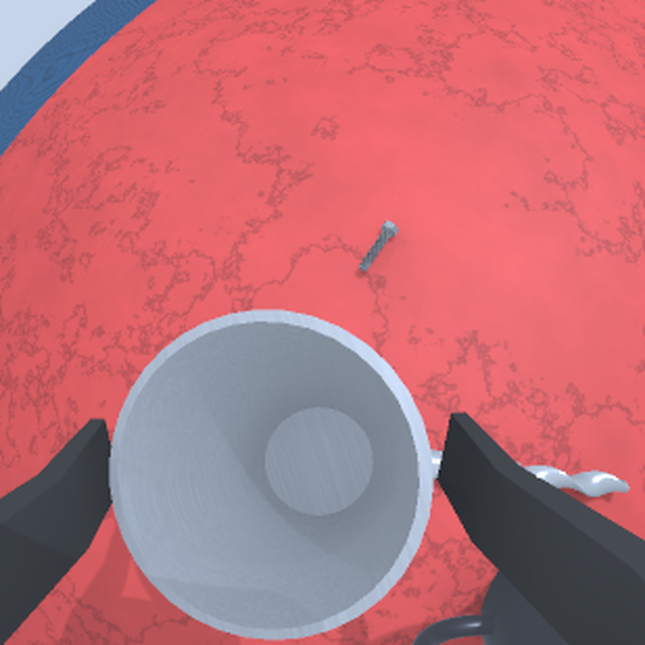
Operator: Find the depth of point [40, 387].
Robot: It's 20.8 centimeters away.
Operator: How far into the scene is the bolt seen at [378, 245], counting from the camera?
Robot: The depth is 19.1 centimeters.
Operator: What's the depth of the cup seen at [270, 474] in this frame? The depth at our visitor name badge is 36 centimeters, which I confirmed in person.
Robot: The depth is 16.7 centimeters.
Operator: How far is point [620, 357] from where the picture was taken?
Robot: That's 15.9 centimeters.
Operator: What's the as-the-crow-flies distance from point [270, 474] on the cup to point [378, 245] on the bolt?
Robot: roughly 12.3 centimeters
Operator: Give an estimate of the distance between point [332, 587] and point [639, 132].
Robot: Estimated: 33.3 centimeters.
